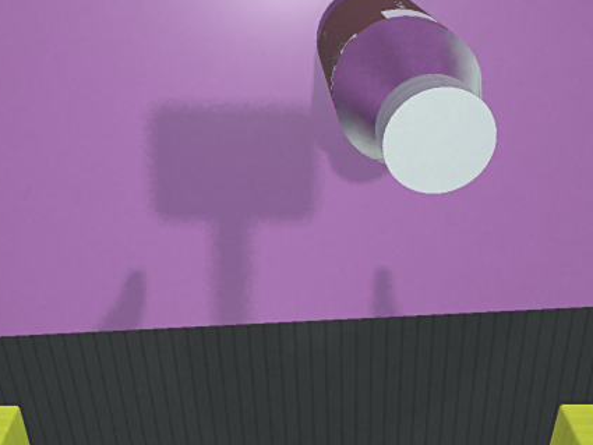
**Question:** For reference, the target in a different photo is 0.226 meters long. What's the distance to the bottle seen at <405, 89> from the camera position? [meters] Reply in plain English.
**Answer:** Close to 0.168 meters.

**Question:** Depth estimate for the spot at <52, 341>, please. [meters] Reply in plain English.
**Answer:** The camera is 1.412 meters from the spot at <52, 341>.

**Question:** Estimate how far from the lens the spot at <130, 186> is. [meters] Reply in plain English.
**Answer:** 0.312 meters from the camera.

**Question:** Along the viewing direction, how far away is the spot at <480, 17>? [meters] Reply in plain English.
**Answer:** It's about 0.28 meters away.

